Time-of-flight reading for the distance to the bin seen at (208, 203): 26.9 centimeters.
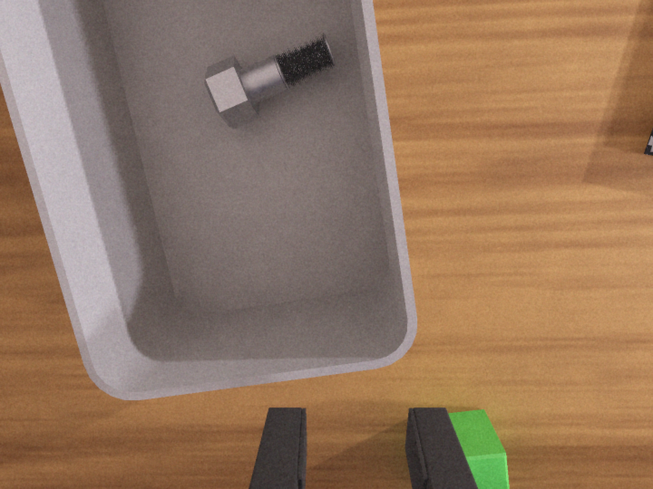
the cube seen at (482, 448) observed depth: 25.4 centimeters.
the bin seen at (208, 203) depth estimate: 26.9 centimeters.
